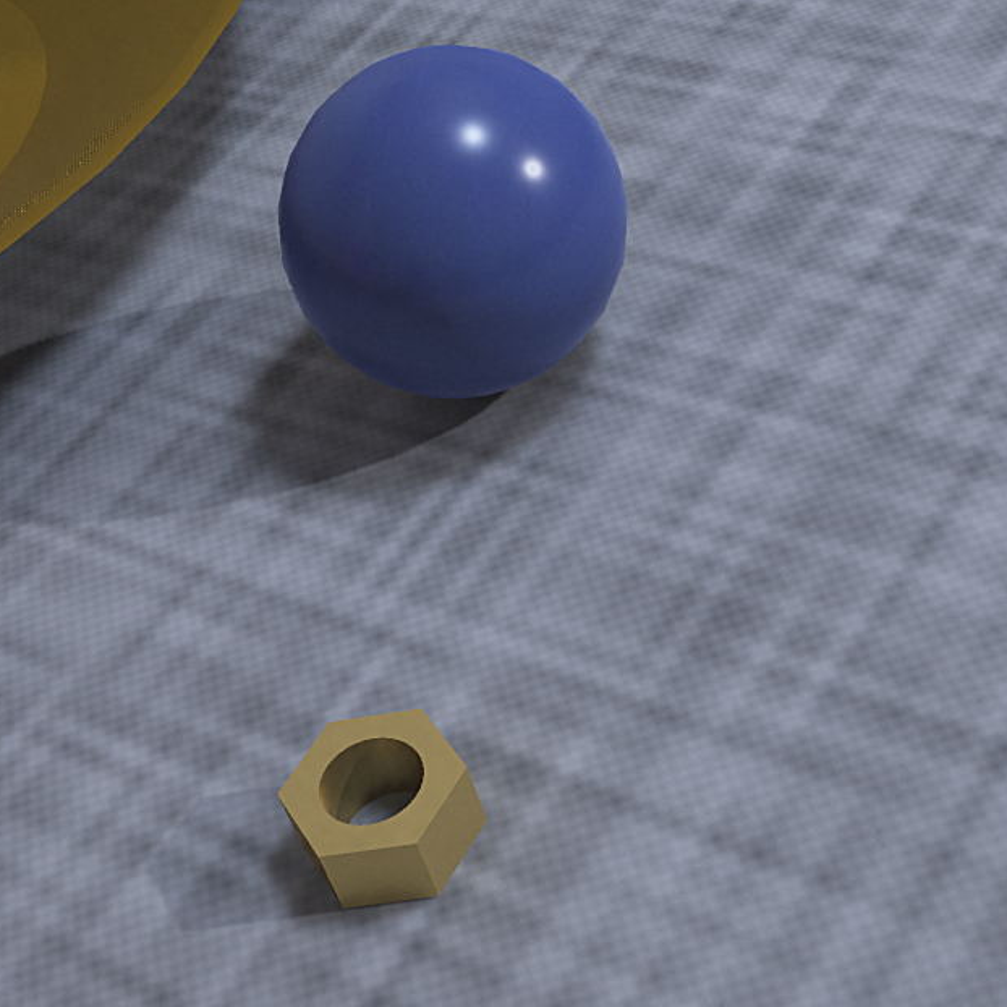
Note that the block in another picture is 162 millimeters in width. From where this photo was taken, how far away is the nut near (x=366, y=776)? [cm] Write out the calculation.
Physical span ≈ 1.7 cm
Edges: (305, 848), (466, 767)
Span in pixels = √((466 − 305)² + (848 − 767)²) = 180 px
Focal length ≈ 2040 px
Depth = focal length × physical span ÷ span in pixels = 2040 × 1.7 ÷ 180 = 19.3 cm
